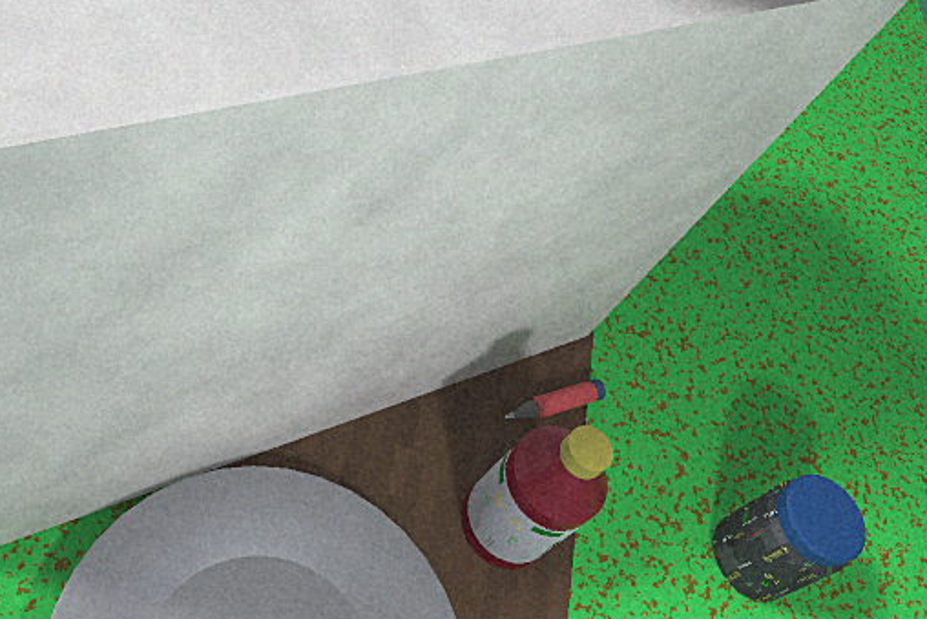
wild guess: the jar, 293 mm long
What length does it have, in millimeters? 109 mm.
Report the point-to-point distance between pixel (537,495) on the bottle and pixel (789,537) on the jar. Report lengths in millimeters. 198 mm.
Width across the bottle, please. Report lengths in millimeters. 62 mm.
